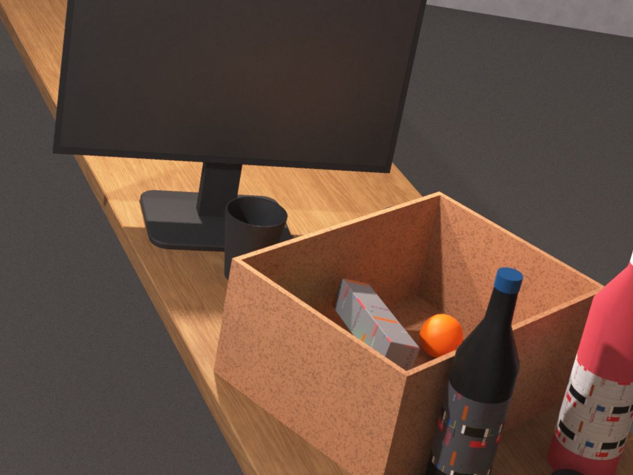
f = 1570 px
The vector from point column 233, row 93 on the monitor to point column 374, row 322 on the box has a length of 1.6 ft.
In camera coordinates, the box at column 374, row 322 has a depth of 6.5 ft.
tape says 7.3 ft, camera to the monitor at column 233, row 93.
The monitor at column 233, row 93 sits 7.3 ft from the camera.
